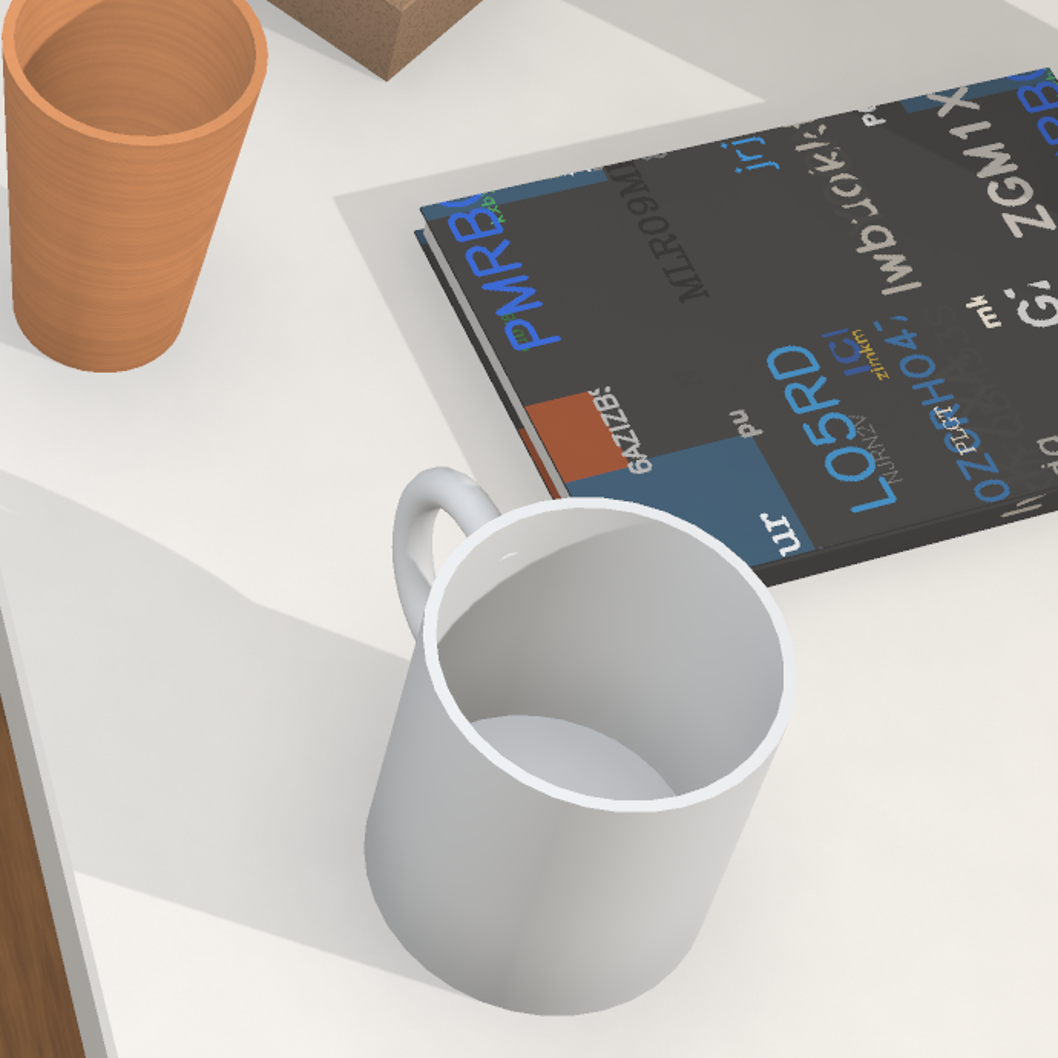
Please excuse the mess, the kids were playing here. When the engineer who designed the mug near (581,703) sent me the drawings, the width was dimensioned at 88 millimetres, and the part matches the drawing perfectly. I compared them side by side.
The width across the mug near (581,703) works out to 88 millimetres.
